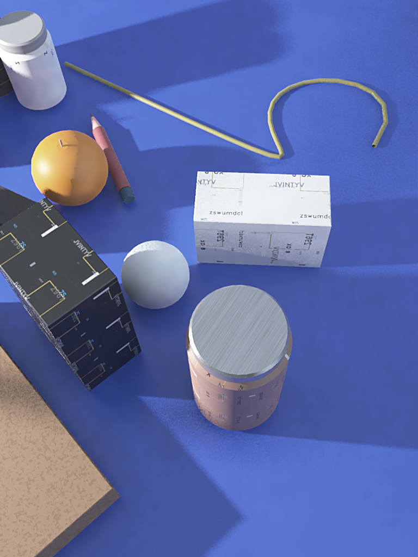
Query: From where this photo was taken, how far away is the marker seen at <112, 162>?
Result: 70cm
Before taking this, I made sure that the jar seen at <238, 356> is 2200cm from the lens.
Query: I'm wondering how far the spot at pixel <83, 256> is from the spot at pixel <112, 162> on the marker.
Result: 24.8cm
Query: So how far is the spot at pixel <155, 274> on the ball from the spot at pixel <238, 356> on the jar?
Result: 15.6cm
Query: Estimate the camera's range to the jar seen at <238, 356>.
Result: That 2200cm doesn't fit this picture. I'd estimate 45.1cm.
